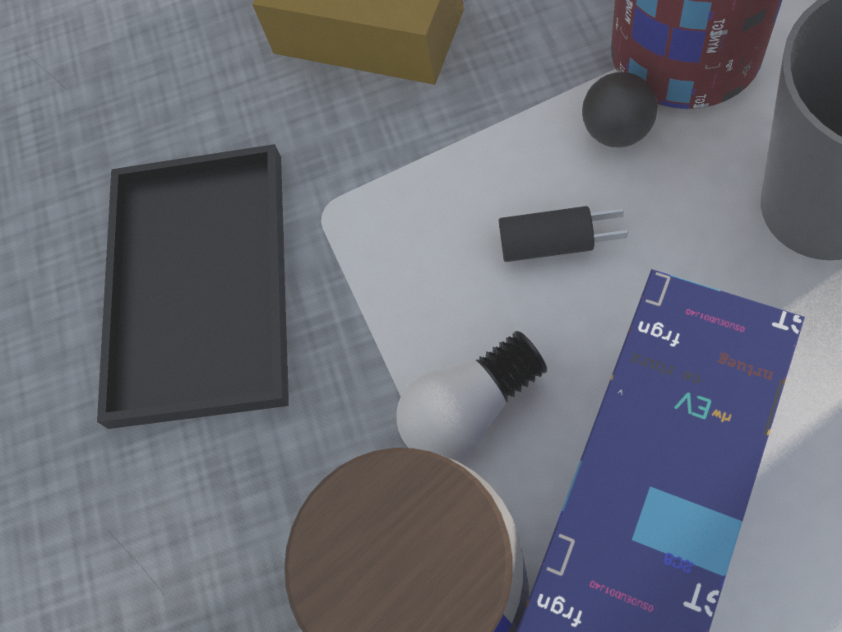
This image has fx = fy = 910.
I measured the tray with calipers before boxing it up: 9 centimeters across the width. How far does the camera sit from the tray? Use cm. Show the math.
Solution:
Actual span ≈ 9.0 cm (as stated)
Opposite edges: (104, 289), (284, 283)
Span in pixels = √((284 - 104)² + (289 - 283)²) = 180 px
Depth = focal length × actual span / span in pixels = 910 × 9.0 / 180 = 45.5 cm
